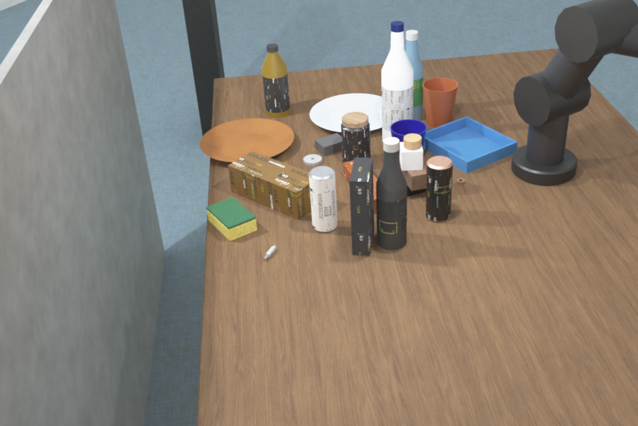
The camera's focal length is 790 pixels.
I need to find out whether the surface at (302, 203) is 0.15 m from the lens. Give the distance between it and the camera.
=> 1.68 m.
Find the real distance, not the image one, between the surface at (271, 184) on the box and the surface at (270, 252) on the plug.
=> 0.18 m.
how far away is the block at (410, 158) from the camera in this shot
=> 1.7 m.
